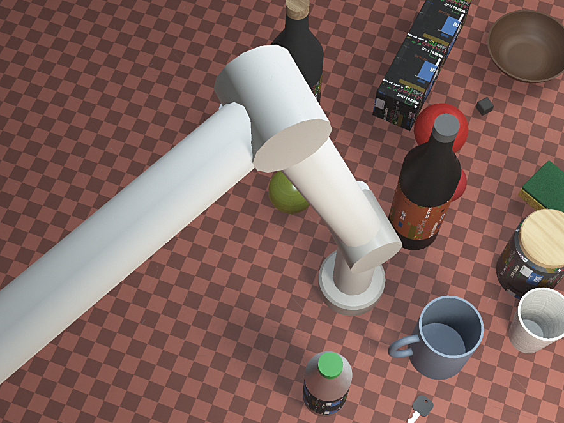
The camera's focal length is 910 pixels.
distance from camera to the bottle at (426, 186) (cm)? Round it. 114 cm
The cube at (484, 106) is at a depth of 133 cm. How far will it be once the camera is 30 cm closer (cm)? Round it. 103 cm
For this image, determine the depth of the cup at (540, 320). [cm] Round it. 120 cm
